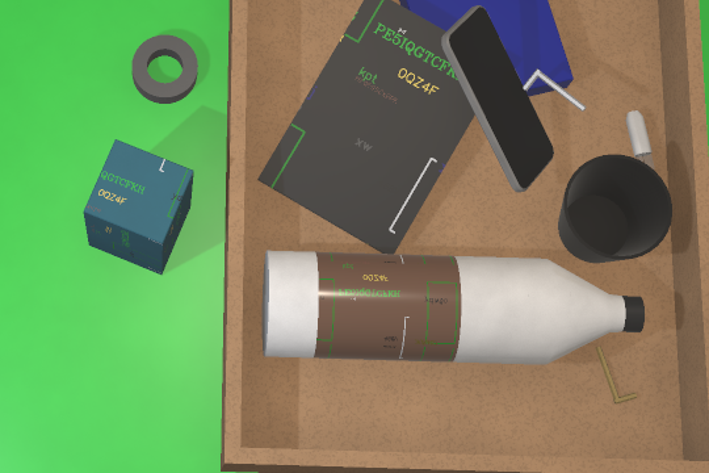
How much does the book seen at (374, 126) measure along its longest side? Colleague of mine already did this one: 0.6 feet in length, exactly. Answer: It's 0.6 feet long.
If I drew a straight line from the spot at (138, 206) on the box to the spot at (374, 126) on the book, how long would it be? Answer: It comes to 0.7 feet.
